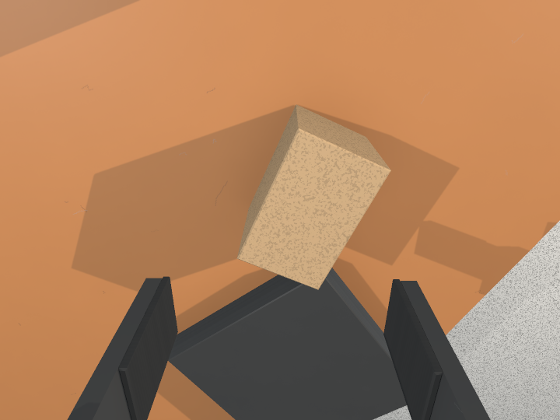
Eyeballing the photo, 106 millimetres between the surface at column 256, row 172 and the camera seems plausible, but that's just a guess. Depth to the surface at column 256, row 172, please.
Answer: Approximately 263 millimetres.
